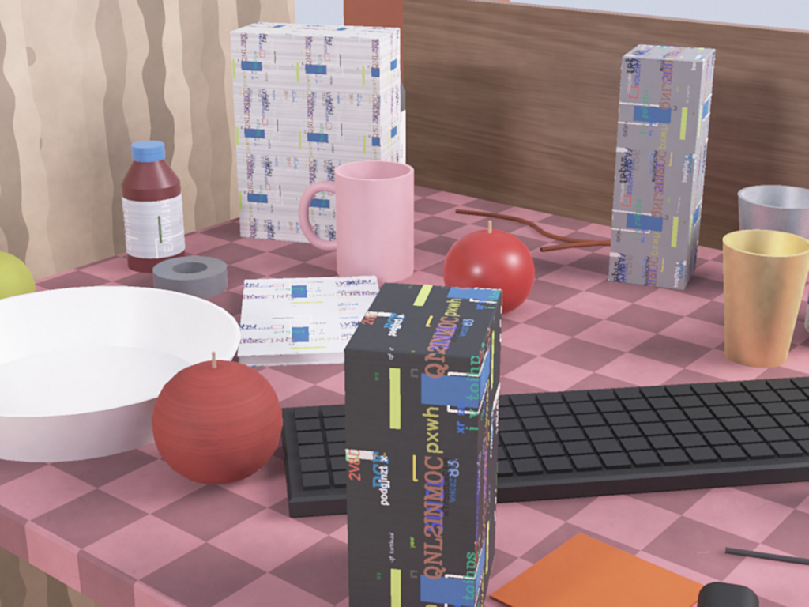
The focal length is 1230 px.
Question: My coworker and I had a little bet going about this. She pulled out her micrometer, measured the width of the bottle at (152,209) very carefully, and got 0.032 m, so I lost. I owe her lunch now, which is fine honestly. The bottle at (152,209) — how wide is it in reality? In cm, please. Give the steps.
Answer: Real size = 3.2 cm (given)
Answer: 3.2 cm
